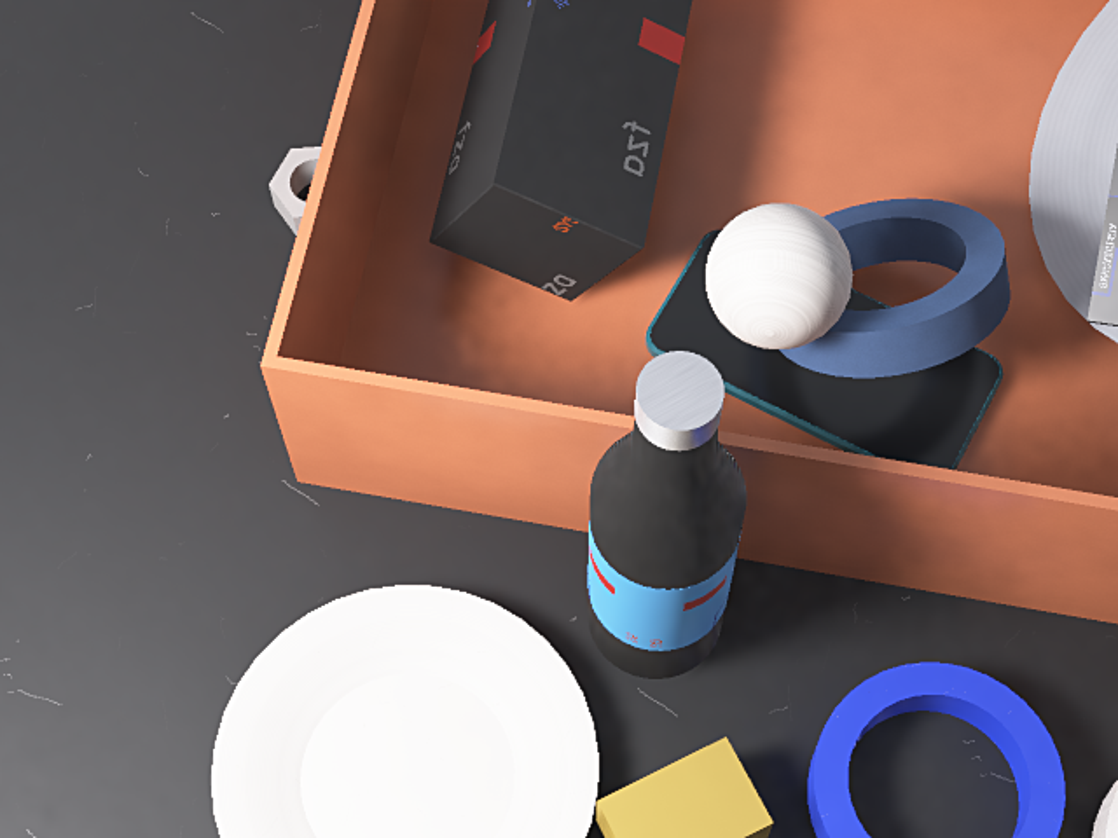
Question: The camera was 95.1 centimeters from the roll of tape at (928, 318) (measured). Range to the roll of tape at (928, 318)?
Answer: 95.1 centimeters.

